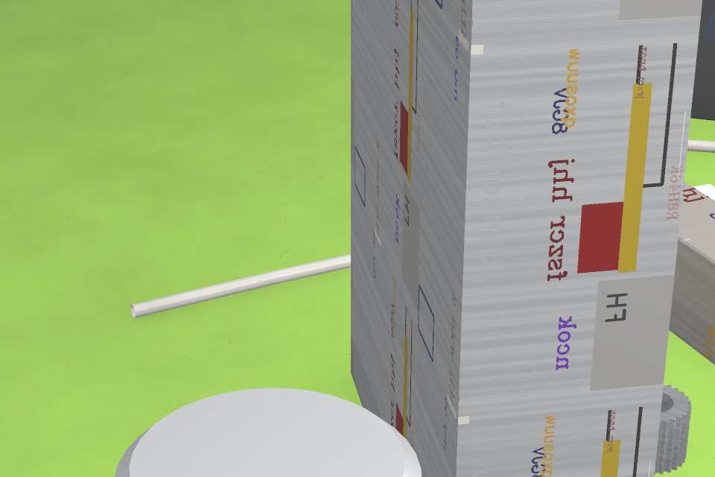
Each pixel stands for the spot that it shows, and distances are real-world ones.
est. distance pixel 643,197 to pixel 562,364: 5.3 cm
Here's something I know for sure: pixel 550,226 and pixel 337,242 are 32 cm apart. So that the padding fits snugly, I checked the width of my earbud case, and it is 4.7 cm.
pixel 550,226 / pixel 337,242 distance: 32 cm
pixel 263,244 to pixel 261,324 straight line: 7.5 cm
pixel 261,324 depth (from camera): 66.7 cm
